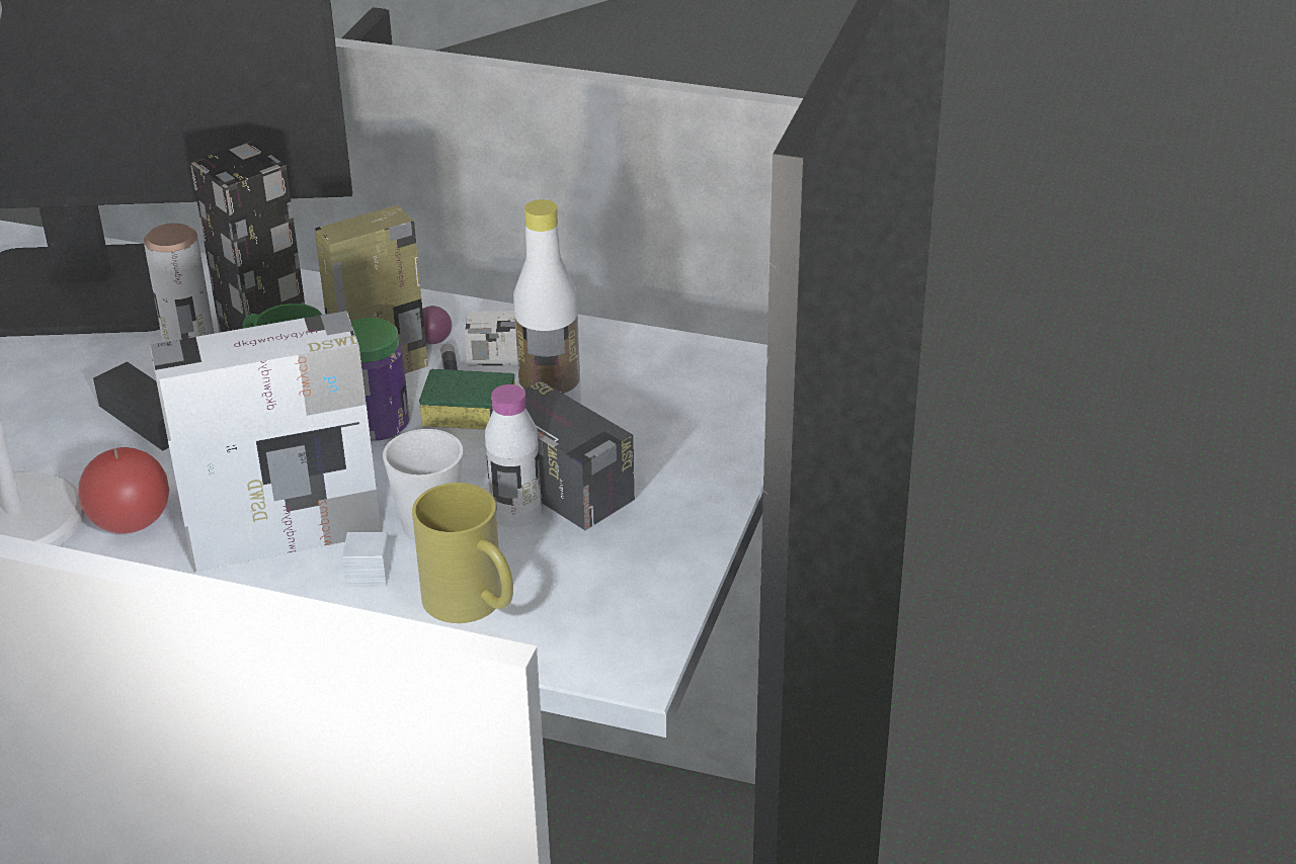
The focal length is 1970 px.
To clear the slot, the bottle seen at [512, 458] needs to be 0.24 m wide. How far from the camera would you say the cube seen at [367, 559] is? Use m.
1.72 m.

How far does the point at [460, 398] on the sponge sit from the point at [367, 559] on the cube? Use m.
0.25 m.

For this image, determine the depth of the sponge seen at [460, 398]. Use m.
1.91 m.

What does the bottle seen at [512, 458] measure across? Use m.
0.05 m.

